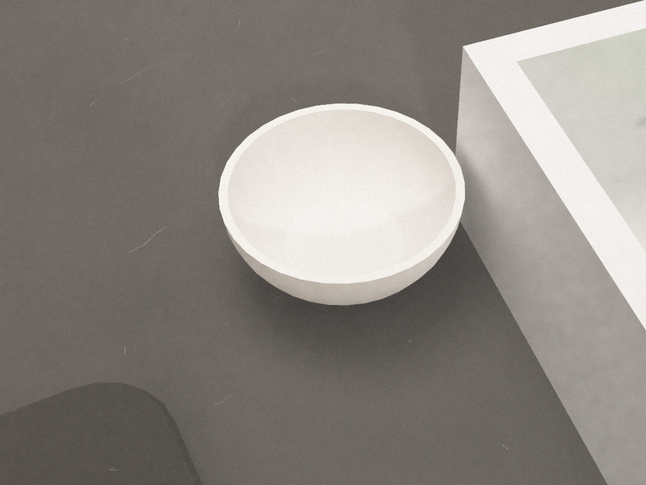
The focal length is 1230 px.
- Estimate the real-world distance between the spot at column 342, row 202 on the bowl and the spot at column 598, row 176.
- 0.092 m.
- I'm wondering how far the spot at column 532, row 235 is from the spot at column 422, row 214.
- 0.062 m.
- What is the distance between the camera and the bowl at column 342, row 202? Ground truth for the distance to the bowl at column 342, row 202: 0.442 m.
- 0.442 m.
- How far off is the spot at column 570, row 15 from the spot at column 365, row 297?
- 0.189 m.
